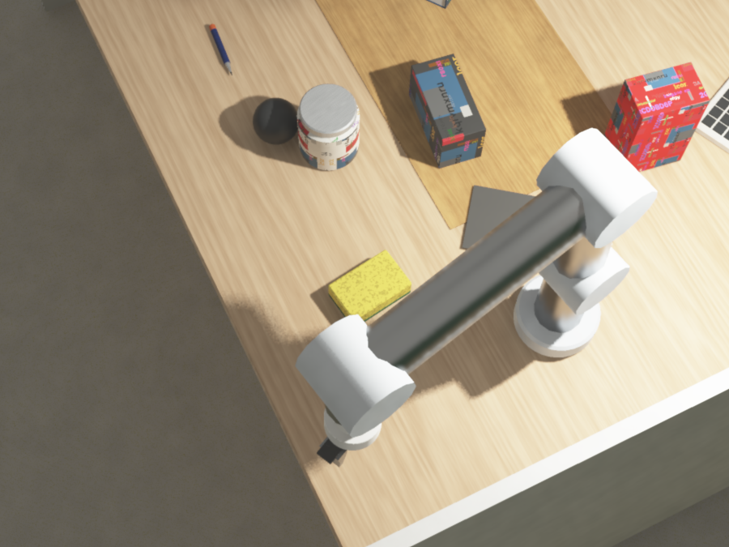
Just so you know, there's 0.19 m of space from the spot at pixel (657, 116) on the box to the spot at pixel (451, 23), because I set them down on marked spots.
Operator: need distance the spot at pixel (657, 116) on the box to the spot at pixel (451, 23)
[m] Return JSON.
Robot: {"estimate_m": 0.19}
